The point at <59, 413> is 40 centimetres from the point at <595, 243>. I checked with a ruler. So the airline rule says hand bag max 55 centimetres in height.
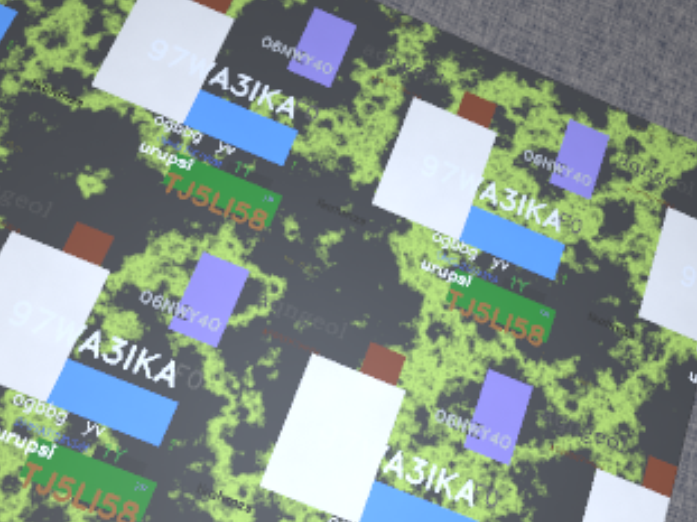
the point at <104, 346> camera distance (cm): 47
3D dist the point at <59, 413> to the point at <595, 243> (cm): 40
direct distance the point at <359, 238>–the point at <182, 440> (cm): 19
